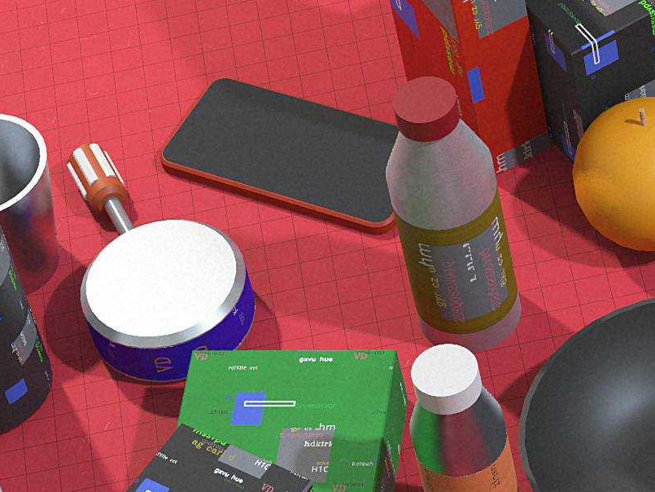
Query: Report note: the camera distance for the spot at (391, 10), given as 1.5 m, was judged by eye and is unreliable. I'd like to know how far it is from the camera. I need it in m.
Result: About 1.73 m.
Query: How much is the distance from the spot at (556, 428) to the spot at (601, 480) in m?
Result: About 0.03 m.
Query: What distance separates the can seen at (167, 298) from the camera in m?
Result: About 1.65 m.
